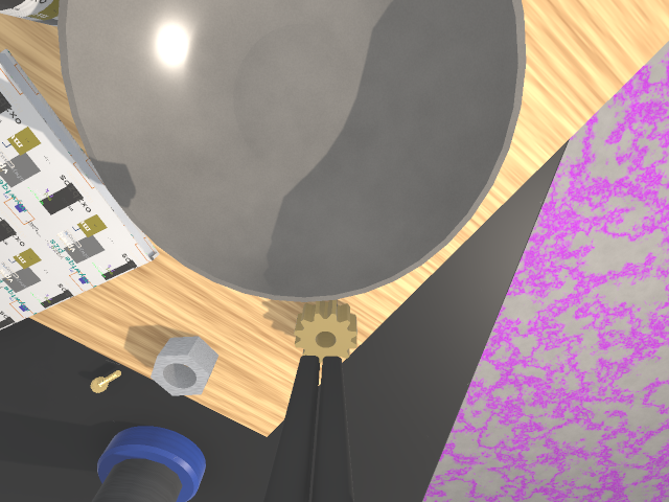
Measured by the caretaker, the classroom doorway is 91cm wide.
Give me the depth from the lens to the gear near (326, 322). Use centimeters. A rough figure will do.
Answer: approx. 22cm
